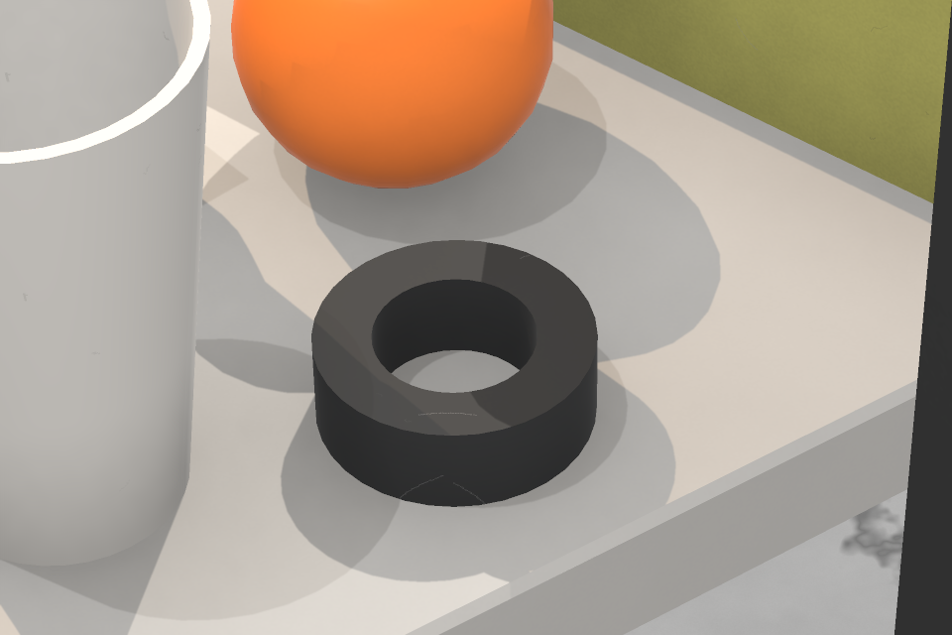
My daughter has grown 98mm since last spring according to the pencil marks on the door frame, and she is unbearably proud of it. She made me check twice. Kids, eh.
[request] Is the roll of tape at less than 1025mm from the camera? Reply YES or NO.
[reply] YES
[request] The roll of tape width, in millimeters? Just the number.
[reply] 54
